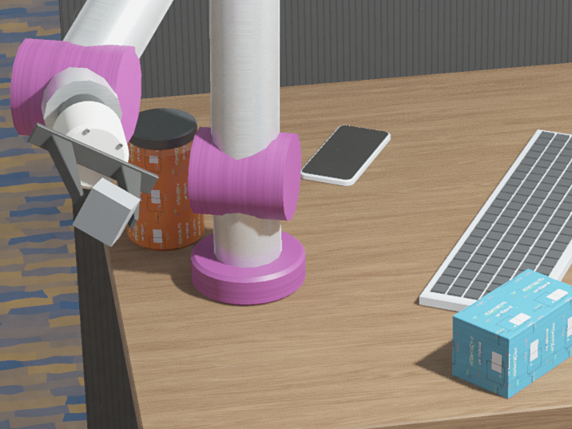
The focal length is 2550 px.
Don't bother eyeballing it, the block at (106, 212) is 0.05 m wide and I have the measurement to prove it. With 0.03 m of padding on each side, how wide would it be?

That would be 0.11 m.

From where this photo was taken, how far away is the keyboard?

3.6 m.

